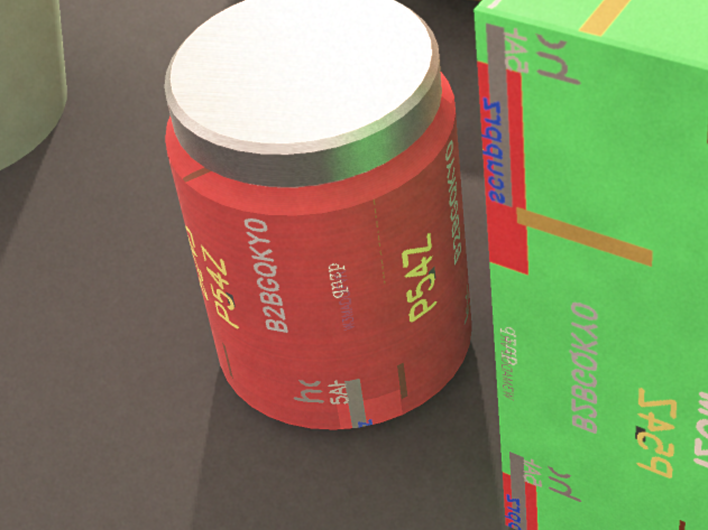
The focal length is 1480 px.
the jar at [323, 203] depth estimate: 384 mm
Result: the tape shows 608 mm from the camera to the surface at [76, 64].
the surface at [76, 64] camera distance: 608 mm
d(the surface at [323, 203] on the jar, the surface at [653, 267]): 99 mm
